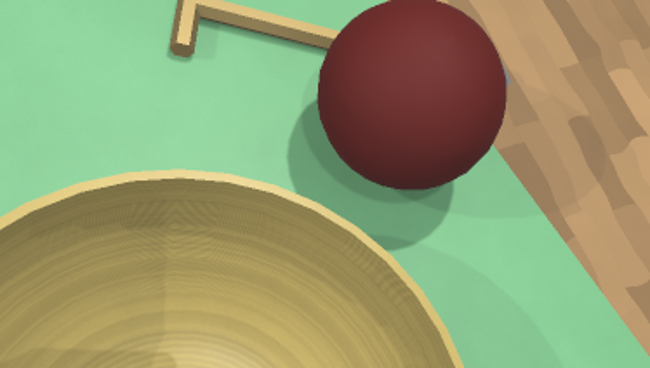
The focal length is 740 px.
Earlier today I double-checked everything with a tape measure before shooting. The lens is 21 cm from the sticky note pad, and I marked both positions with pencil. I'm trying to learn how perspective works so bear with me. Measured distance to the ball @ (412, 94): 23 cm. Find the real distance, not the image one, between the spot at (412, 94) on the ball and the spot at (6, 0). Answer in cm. 14.8 centimeters.
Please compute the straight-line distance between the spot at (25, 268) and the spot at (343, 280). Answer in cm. 8.8 centimeters.
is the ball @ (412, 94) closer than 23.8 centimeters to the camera Yes.
